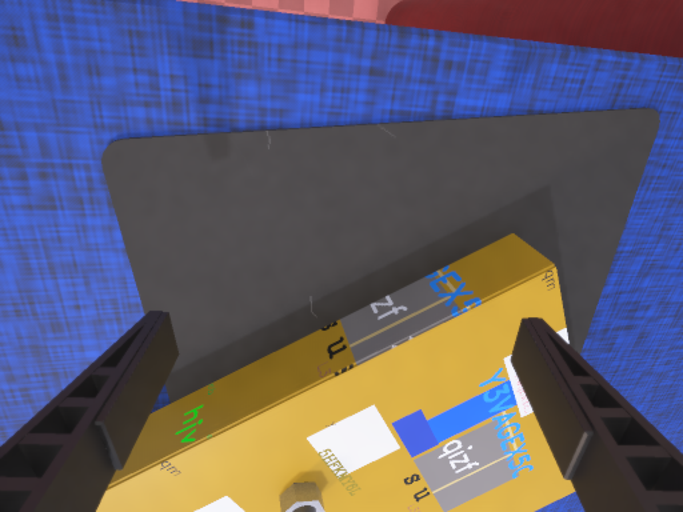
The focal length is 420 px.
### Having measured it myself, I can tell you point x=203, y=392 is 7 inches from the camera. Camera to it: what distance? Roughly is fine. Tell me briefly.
Using the given value, 7 inches.

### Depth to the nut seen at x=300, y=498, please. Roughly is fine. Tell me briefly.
It's 7 inches away.

